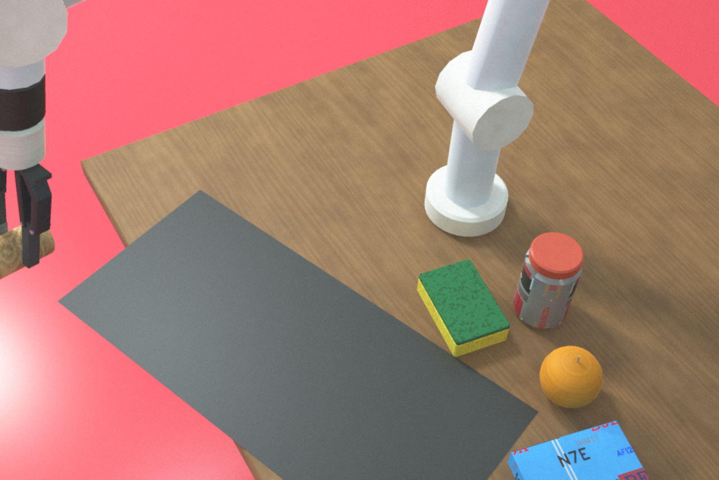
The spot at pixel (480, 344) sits 104 cm from the camera.
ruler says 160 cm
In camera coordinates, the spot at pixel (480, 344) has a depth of 160 cm.
